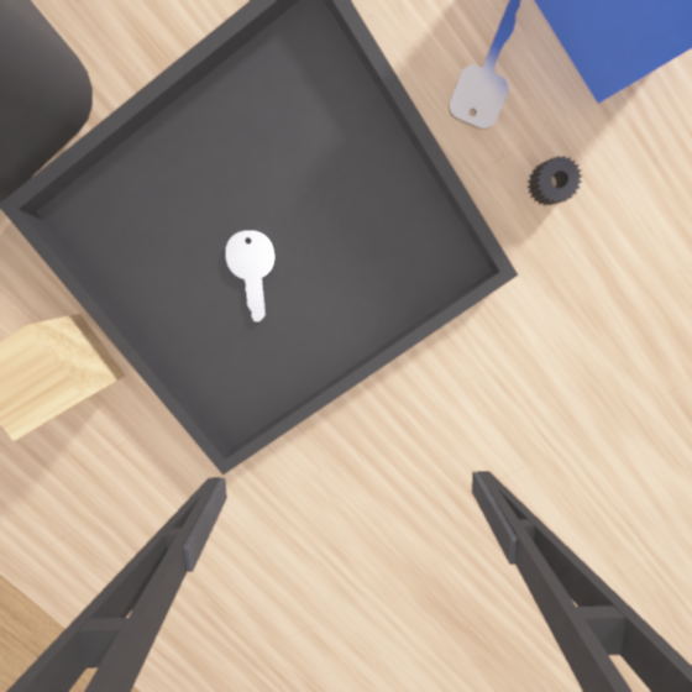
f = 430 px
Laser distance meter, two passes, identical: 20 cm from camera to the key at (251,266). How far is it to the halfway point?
That comes to 10 cm.
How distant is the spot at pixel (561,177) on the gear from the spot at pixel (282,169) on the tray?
Straight line: 12.6 cm.
